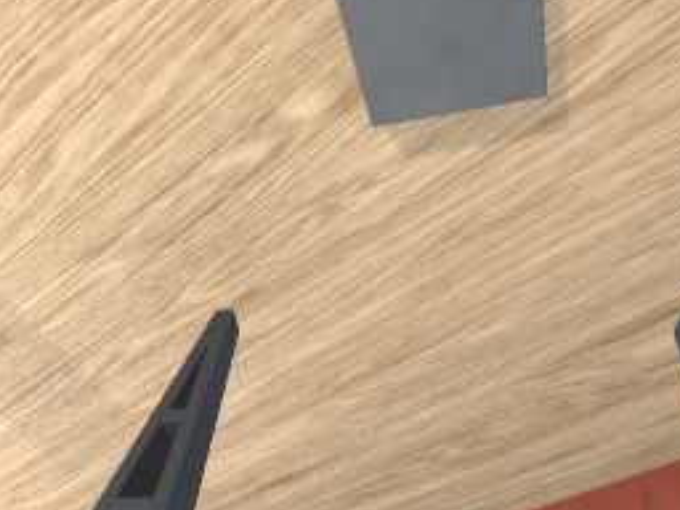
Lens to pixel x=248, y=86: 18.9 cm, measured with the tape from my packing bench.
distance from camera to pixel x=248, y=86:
18.9 cm
